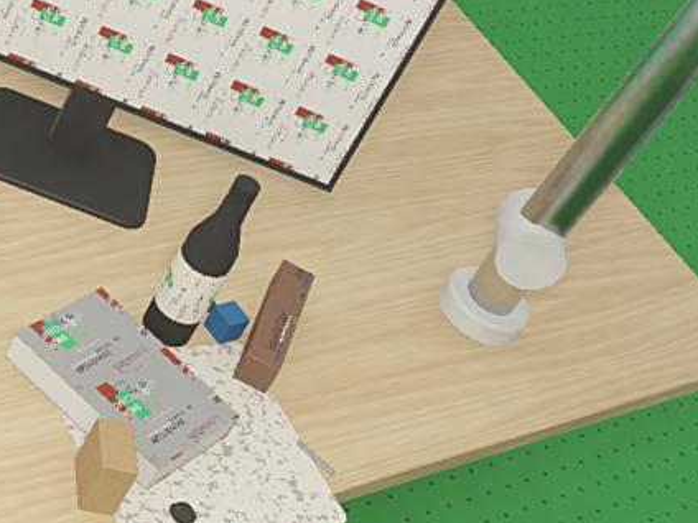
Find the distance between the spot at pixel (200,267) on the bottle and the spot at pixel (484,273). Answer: Looks like 0.46 metres.
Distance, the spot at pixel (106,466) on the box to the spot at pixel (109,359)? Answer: Estimated: 0.19 metres.
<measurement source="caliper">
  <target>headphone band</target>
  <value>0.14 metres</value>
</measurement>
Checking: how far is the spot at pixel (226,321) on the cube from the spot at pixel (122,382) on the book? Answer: The distance is about 0.19 metres.
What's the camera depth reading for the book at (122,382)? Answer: It's roughly 2.2 metres from the lens.
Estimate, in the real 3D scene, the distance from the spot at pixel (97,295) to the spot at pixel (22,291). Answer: It's about 0.08 metres.
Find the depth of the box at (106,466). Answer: Depth: 2.06 metres.
